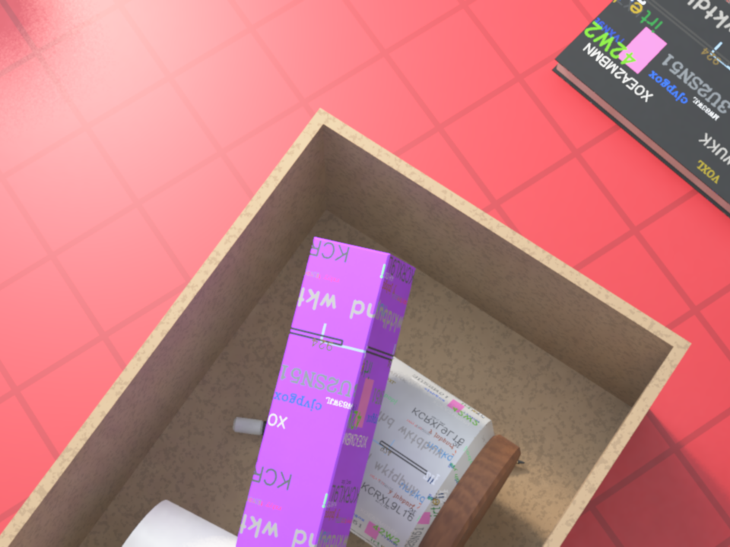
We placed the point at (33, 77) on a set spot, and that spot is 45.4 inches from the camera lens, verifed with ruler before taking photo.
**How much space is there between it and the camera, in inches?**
45.4 inches

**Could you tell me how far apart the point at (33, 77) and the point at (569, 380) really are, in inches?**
~16.1 inches

